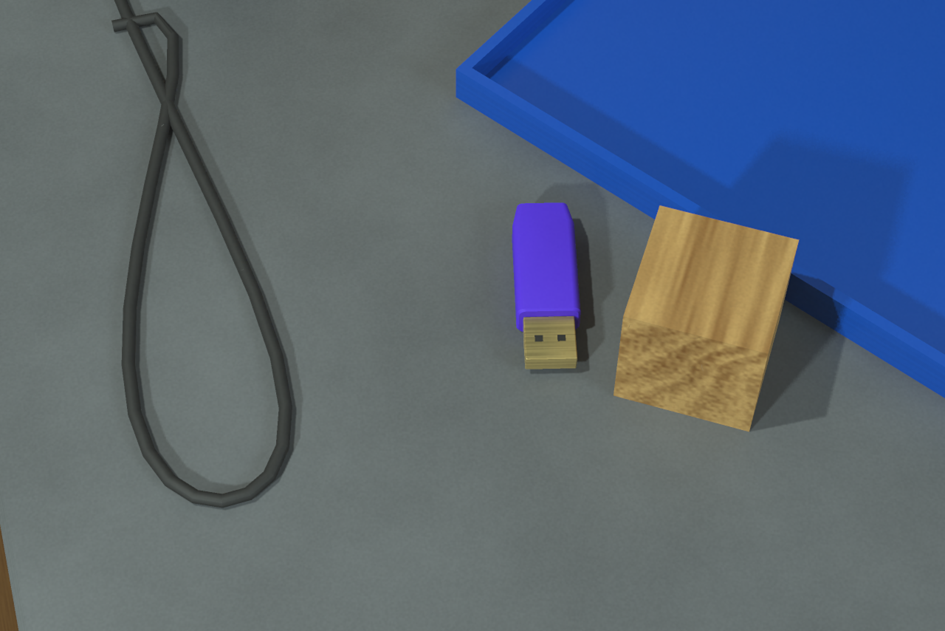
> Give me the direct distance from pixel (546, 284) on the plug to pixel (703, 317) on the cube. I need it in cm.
4.7
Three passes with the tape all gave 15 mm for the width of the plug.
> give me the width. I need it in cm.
1.5
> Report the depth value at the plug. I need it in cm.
43.5
